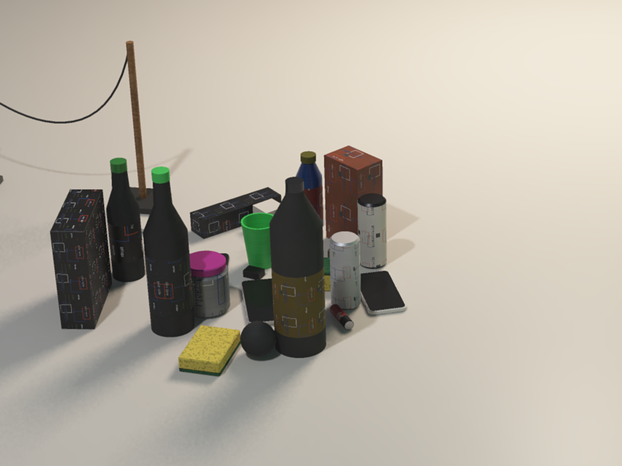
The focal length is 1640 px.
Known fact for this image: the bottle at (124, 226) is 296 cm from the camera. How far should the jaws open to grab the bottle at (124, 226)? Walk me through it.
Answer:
Distance ≈ 296.0 cm, as given
Edge pixels: (107, 221), (140, 218)
Apparent span = √((140 − 107)² + (221 − 218)²) = 33 px
Real span = distance × apparent span ÷ focal length = 296.0 × 33 ÷ 1640 = 6.0 cm
